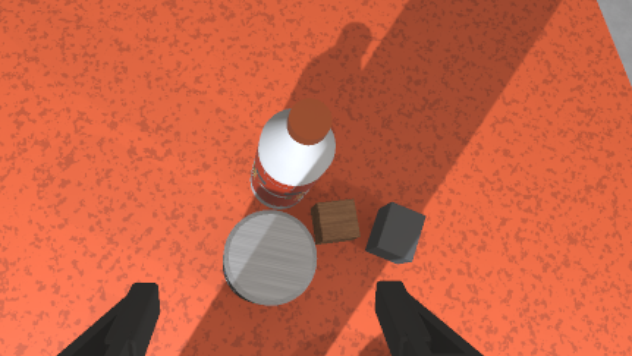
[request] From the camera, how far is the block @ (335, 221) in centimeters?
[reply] 47.1
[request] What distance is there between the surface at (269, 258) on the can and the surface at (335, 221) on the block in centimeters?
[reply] 10.9
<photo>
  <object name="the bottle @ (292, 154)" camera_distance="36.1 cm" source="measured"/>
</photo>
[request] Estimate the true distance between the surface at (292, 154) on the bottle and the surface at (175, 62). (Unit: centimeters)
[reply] 24.2
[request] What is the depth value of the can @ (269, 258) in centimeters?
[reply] 38.4
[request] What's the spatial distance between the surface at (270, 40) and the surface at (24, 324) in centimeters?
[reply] 38.8
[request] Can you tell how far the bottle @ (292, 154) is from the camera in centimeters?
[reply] 36.1
